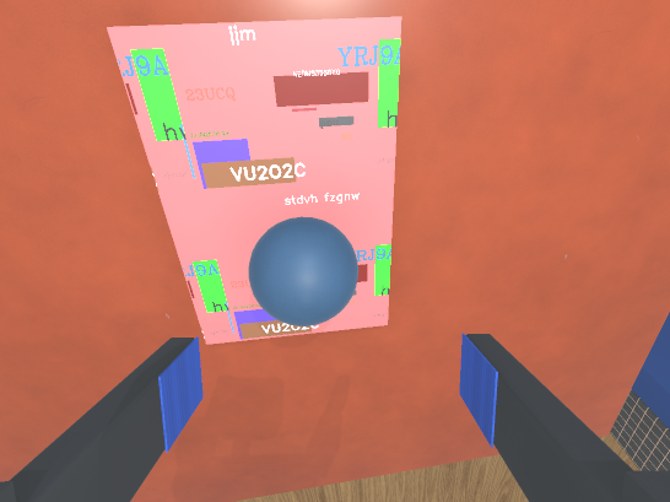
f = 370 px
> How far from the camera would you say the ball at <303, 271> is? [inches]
Maybe 7.6 inches.
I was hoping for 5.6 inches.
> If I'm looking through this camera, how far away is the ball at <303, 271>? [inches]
That's 7.6 inches.
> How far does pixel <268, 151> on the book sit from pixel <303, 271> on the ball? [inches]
3.1 inches
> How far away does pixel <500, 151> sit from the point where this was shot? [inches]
Estimated at 9.8 inches.
